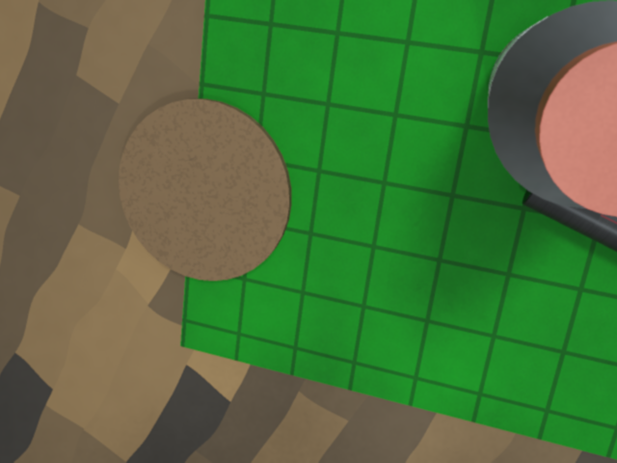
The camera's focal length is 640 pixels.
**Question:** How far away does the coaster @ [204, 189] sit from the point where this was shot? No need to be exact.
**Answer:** I'd estimate 29 centimetres.

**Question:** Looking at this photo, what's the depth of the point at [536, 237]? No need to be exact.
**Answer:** 26 centimetres or so.

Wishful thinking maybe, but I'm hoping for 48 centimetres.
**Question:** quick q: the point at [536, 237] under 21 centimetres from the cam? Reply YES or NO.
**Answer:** NO

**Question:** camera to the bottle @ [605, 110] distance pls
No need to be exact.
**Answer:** It's 11 centimetres away.

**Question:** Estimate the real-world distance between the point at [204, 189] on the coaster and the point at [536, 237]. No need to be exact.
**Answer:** Looks like 15 centimetres.

